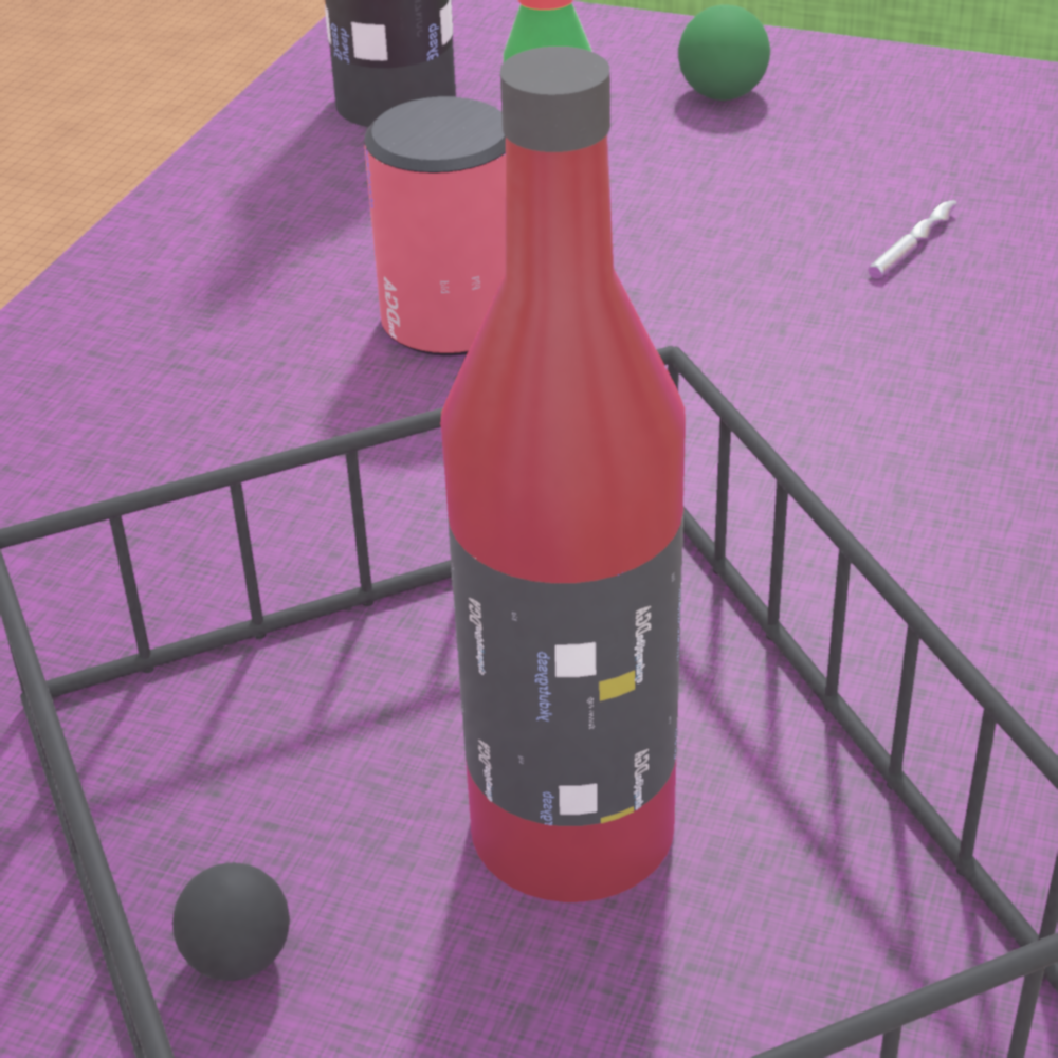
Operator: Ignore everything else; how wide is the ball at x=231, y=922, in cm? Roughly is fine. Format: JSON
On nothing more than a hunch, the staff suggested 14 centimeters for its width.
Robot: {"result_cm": 4}
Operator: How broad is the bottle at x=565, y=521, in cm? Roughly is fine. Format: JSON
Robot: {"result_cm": 7}
